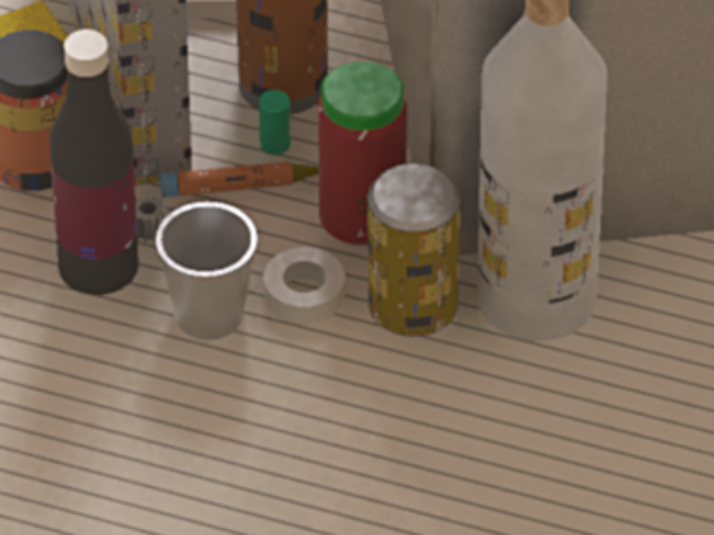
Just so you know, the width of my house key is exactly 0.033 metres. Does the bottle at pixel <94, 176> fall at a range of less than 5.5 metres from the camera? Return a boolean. True
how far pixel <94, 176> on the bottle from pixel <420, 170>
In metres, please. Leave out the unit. 0.24
